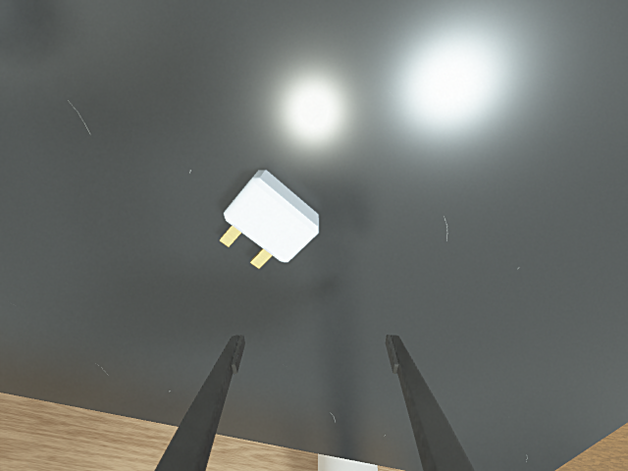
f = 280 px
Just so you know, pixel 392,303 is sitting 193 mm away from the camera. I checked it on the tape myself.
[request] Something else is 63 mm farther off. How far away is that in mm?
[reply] 256
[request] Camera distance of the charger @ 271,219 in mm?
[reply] 141
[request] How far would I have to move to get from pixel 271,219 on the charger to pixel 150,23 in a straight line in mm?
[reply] 101
